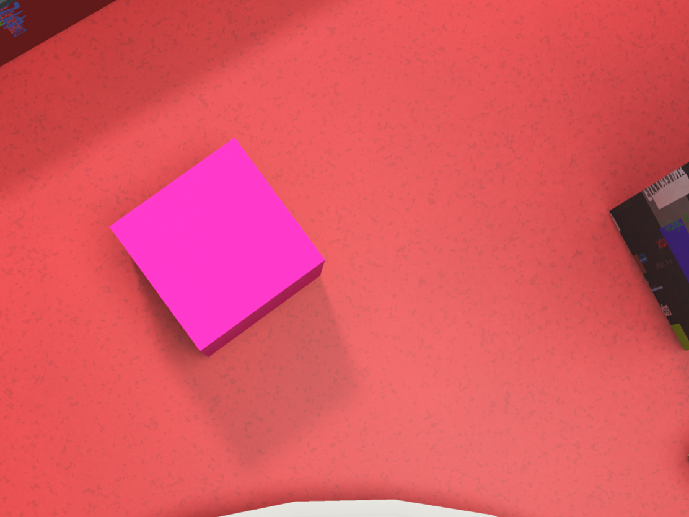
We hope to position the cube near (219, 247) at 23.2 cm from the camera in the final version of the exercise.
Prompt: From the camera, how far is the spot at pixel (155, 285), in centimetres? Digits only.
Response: 29.1

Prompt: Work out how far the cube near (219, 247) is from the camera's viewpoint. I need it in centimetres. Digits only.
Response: 29.2

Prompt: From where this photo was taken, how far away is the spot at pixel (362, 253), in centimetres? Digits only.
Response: 32.7

